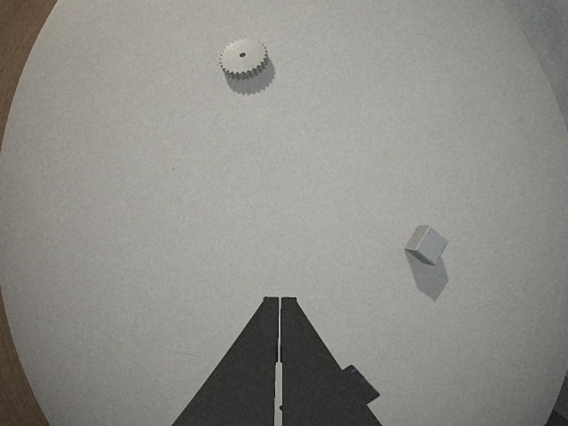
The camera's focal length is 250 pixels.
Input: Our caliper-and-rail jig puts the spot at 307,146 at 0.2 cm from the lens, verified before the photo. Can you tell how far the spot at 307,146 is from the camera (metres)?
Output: Roughly 0.204 metres. The 0.2 cm figure must have the wrong number or unit.
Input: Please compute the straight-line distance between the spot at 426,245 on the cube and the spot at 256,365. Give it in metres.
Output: About 0.154 metres.
